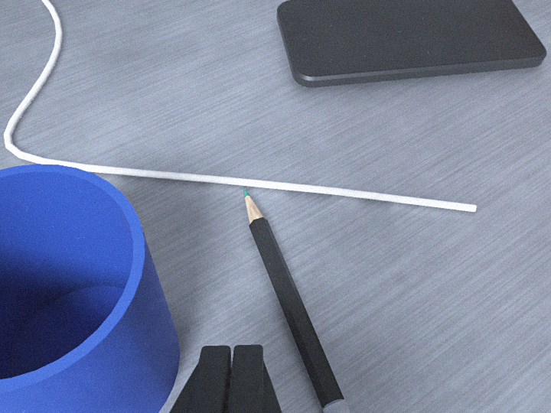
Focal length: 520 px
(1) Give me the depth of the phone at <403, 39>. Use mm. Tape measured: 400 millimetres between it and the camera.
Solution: 400 millimetres.
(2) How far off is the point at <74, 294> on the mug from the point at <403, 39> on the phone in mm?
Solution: Roughly 297 millimetres.
